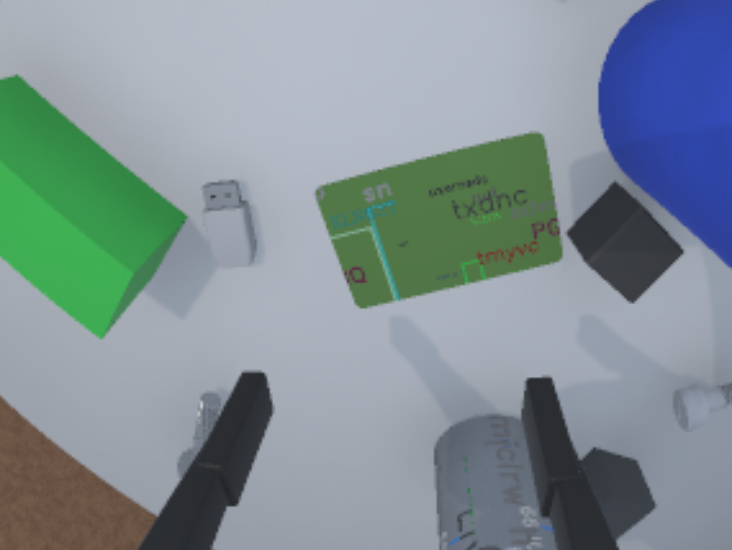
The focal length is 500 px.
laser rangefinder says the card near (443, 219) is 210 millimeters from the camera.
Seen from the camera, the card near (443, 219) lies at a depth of 210 millimeters.
